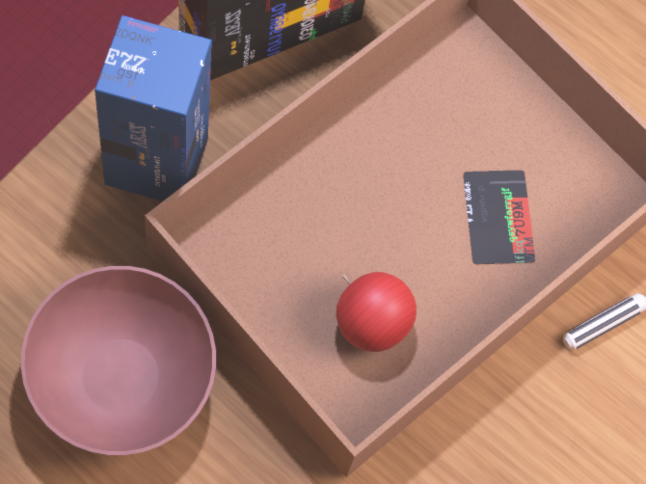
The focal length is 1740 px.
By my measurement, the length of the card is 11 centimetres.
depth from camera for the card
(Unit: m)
Approximately 1.98 m
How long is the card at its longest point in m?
0.11 m
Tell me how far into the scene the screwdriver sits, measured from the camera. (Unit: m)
Approximately 1.91 m
